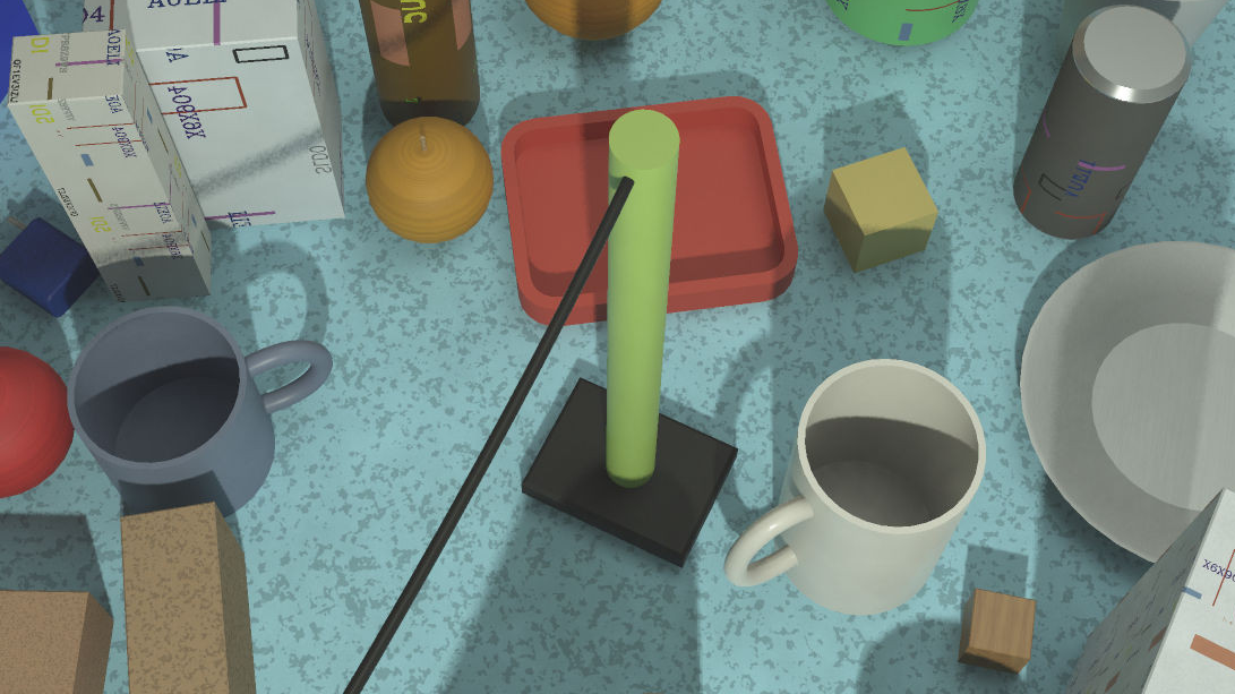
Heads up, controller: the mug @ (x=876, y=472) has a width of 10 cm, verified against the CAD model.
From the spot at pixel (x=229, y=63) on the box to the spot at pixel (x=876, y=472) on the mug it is 48 cm.
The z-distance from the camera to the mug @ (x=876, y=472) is 112 cm.
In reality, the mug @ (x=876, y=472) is 10 cm wide.
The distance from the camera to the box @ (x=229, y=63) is 103 cm.
